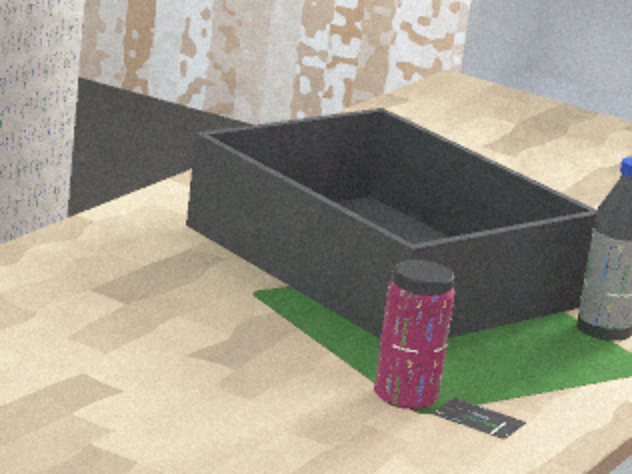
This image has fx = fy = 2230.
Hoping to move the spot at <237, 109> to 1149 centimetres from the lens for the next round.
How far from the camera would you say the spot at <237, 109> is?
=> Roughly 543 centimetres.
